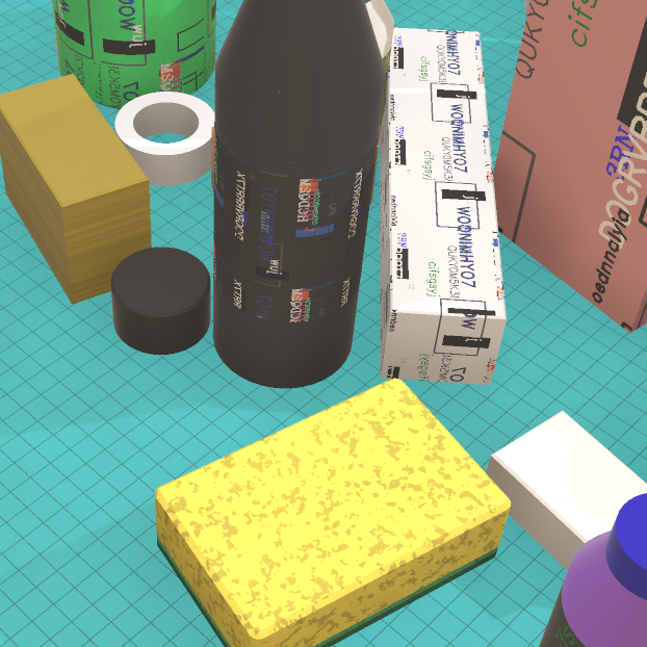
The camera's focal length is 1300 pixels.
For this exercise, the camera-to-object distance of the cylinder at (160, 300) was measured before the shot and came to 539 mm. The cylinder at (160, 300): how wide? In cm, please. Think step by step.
Distance = 53.9 cm, as given
Endpoints: (111, 300), (209, 300)
Span in the image = 209 - 111 = 98 px
True span = distance * span in the image / focal length = 53.9 * 98 / 1300 = 4.1 cm
